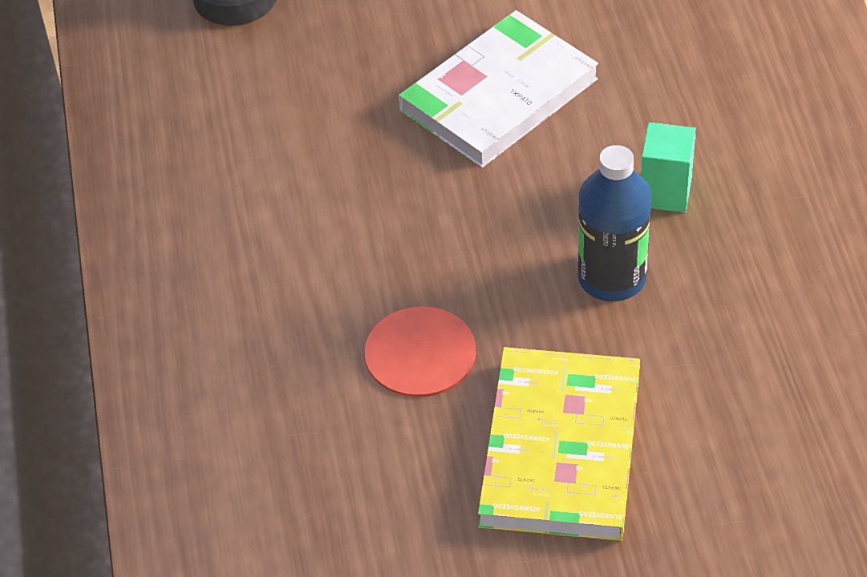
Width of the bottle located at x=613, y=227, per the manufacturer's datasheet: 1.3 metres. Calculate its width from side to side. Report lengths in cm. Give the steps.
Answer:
1.3 metres can't be right, so I'll go by the picture.
Distance from the camera: about 179.1 cm
Edge pixels: (578, 222), (649, 224)
Apparent size = sqrt((649 - 578)^2 + (224 - 222)^2) = 71 px
Focal length: about 1980 px
Physical size = distance from the camera * apparent size / focal length = 179.1 * 71 / 1980 = 6.4 cm
